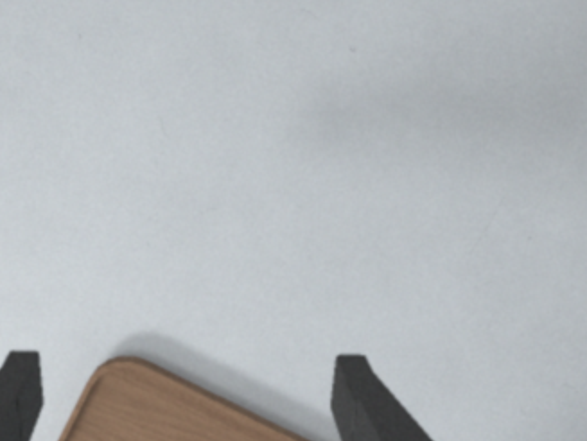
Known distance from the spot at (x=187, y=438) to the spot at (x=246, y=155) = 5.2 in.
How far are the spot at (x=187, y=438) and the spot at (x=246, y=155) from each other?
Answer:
The Euclidean distance from the spot at (x=187, y=438) to the spot at (x=246, y=155) measures 5.2 in.
